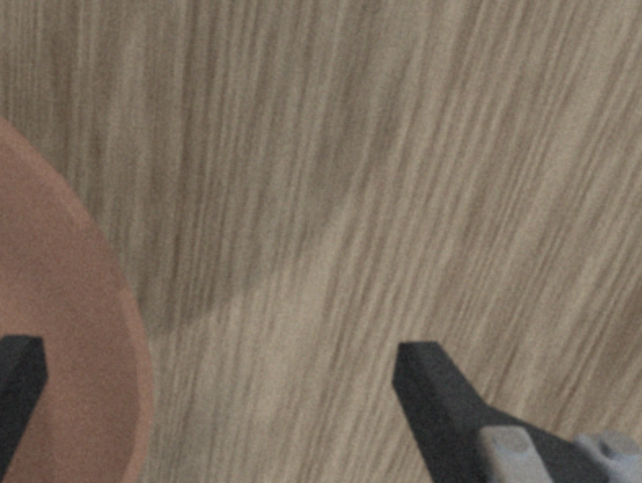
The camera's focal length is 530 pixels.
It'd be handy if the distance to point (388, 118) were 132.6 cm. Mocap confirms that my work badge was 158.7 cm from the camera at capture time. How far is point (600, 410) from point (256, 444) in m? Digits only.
0.11
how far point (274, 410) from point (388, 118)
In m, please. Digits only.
0.097
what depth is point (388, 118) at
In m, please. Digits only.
0.139
